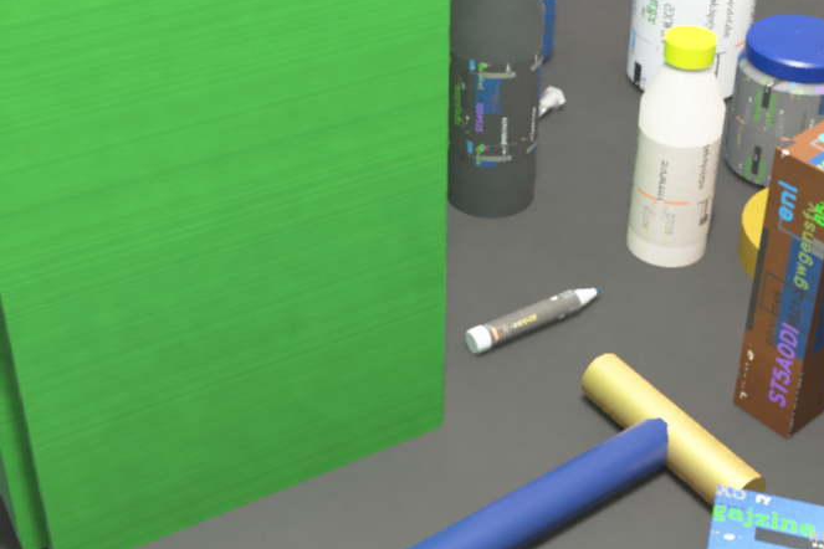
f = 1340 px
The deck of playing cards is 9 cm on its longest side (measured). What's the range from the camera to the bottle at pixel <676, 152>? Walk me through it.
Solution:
True size ~ 4.9 cm
Endpoints: (637, 140), (719, 151)
Apparent size = sqrt((719 - 637)**2 + (151 - 140)**2) = 83 px
Distance from the camera = focal length * true size / apparent size = 1340 * 4.9 / 83 = 79.1 cm
